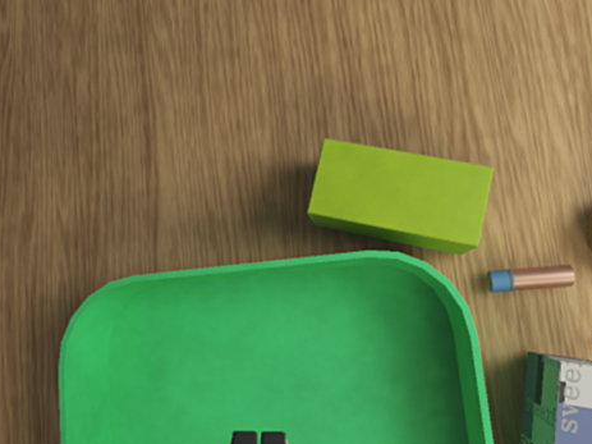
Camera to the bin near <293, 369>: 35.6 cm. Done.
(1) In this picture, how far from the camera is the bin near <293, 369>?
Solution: Along the camera's viewing axis, the bin near <293, 369> is 35.6 cm out.
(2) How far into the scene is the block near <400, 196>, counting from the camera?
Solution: The scene depth at the block near <400, 196> is 31.2 cm.
